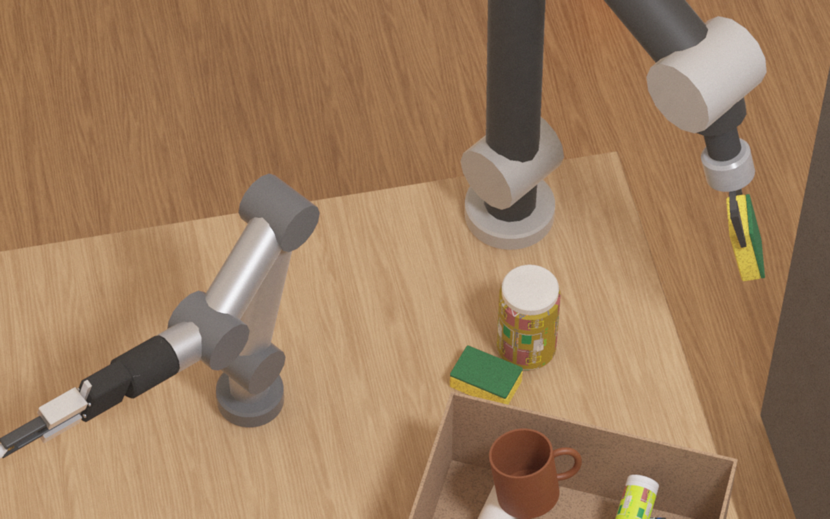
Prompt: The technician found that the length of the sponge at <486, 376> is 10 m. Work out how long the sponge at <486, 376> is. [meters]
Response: Roughly 0.1 m. The 10 m figure must have the wrong number or unit.

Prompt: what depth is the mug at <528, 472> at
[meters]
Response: 3.55 m

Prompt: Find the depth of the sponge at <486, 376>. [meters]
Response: 3.71 m

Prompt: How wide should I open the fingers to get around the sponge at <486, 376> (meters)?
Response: 0.07 m

